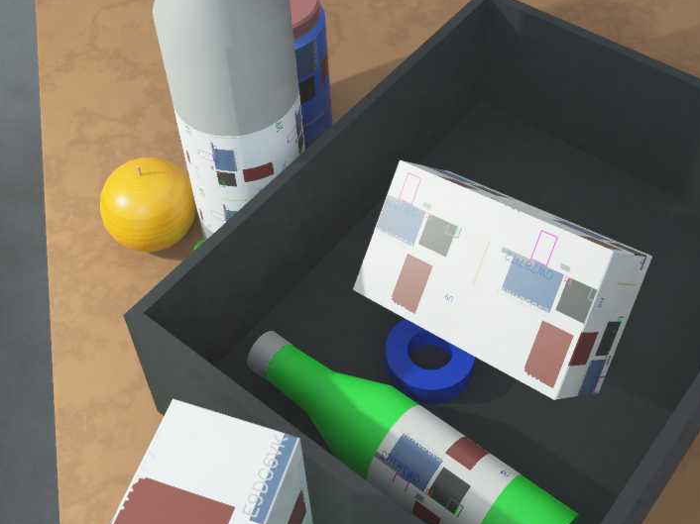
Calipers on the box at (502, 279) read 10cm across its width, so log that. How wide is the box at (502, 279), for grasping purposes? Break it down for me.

Actual span = 10.0 cm (as stated)
So the width is 10.0 cm.
